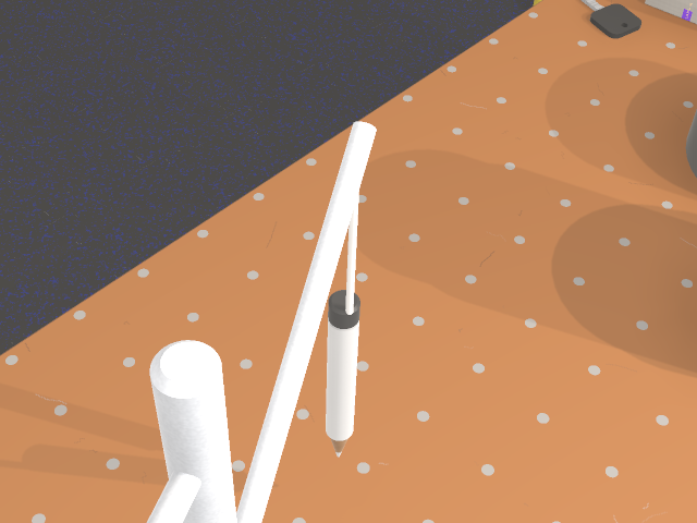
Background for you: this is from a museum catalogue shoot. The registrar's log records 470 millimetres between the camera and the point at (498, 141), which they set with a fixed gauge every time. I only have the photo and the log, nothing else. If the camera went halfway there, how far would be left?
235 millimetres
